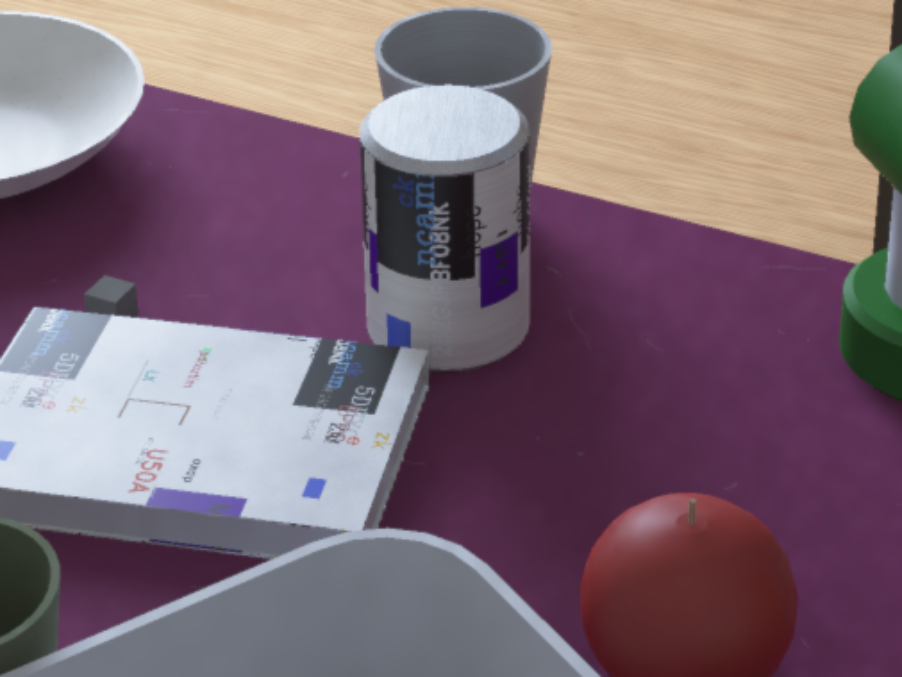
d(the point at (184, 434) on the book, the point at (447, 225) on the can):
14.1 centimeters.
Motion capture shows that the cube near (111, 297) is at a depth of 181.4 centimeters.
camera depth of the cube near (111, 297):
181.4 centimeters.
